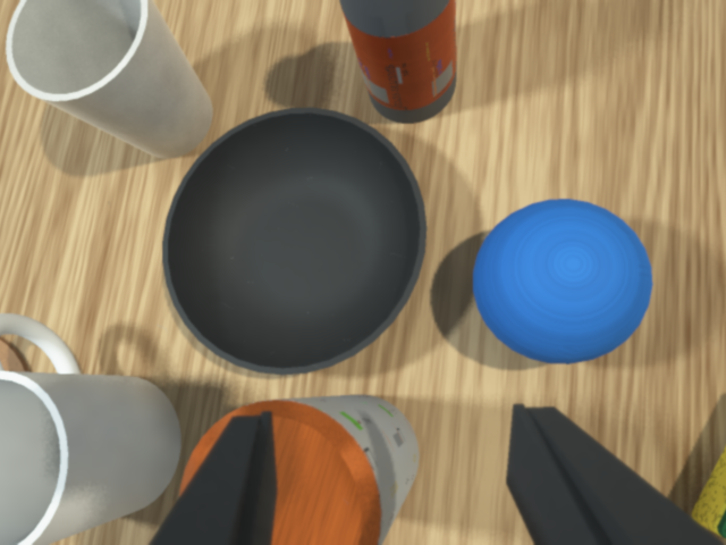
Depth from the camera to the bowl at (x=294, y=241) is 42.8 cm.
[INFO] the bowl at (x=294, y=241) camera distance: 42.8 cm
